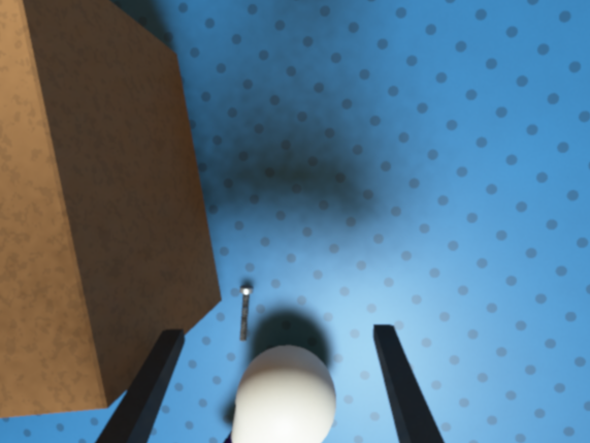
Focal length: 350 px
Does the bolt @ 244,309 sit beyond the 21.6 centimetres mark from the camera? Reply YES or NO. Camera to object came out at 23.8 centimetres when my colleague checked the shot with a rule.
YES
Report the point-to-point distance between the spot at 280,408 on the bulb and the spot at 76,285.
Straight line: 12.1 centimetres.
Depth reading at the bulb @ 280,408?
18.6 centimetres.
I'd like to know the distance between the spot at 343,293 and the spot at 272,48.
I get 16.8 centimetres.
